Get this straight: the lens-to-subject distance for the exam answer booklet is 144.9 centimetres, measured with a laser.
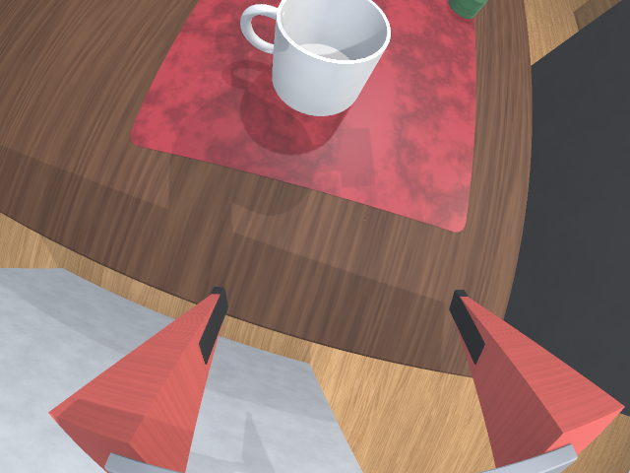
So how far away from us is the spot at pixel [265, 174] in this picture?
Around 27.4 centimetres.
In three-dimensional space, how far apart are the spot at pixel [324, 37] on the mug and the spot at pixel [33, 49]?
Somewhere around 38.1 centimetres.
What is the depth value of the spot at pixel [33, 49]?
It's about 24.1 centimetres away.
